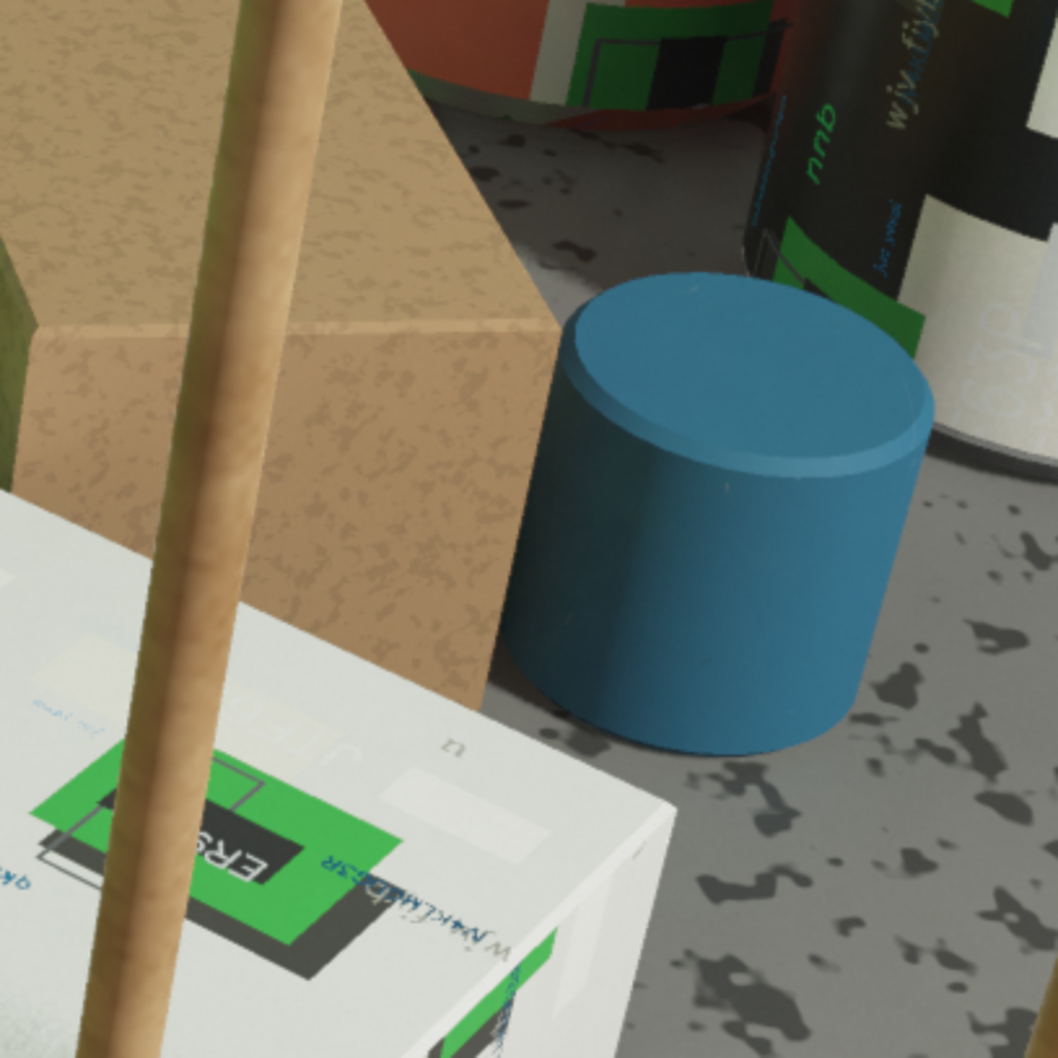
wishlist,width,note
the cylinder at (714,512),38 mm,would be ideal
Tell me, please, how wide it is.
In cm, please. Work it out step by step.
Depth ≈ 41.4 cm
Edges: (532, 470), (892, 560)
Size in pixels = √((892 - 532)² + (560 - 470)²) = 371 px
Focal length ≈ 4330 px
Physical size = depth · size in pixels / focal length = 41.4 · 371 / 4330 = 3.5 cm
